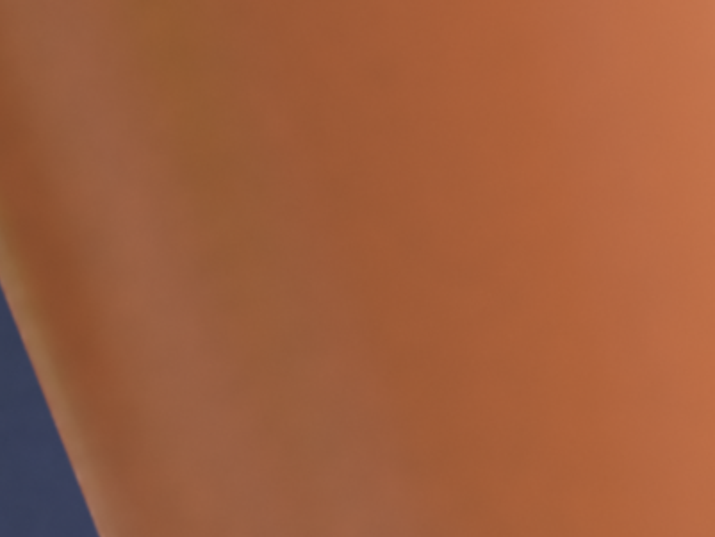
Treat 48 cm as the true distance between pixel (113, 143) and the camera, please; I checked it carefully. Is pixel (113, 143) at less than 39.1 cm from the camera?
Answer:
No
